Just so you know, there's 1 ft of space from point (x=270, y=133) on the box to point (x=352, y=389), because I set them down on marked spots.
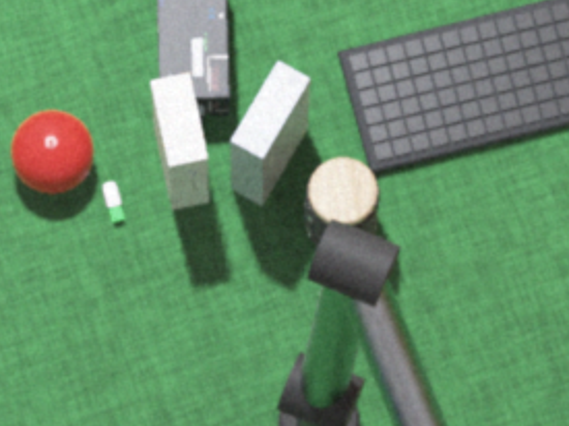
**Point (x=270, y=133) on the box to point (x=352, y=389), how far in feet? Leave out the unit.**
1

